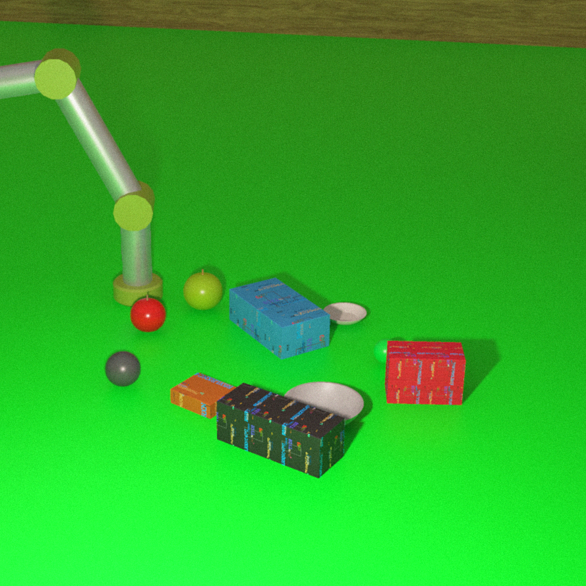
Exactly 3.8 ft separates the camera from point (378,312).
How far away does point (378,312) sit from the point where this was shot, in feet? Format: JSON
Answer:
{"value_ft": 3.8}
